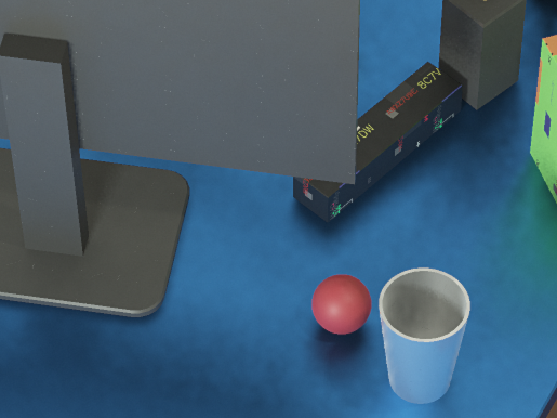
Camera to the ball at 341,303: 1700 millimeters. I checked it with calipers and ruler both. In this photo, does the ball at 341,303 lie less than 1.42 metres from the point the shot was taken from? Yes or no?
no
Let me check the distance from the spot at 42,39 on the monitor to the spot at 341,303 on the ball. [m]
about 0.27 metres
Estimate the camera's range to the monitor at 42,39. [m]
about 1.62 metres
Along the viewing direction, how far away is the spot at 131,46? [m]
about 1.61 metres
